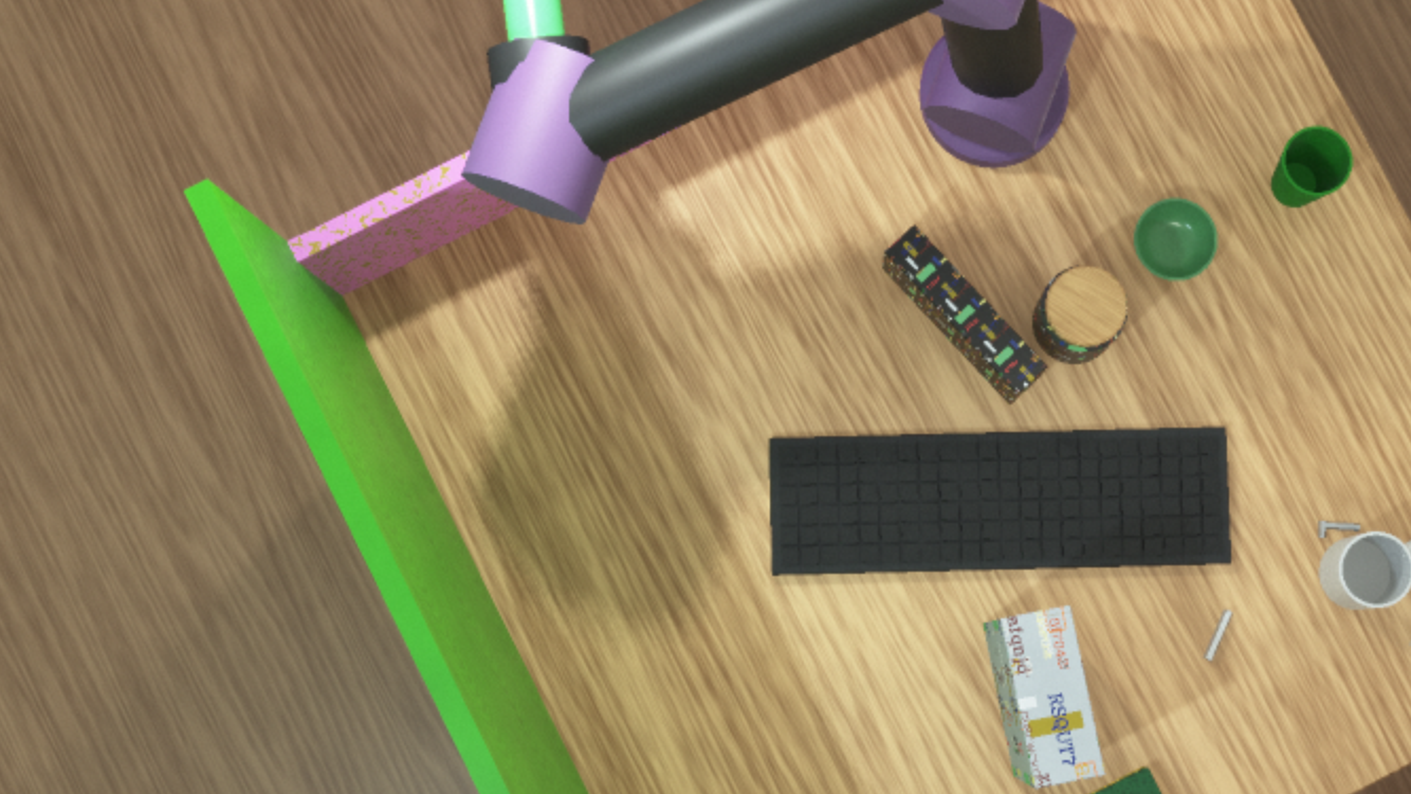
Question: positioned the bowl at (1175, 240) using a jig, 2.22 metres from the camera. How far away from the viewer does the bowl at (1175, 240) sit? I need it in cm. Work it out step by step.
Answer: Depth: about 222.0 cm (given)
There's nothing to calculate: the depth is 222.0 cm.
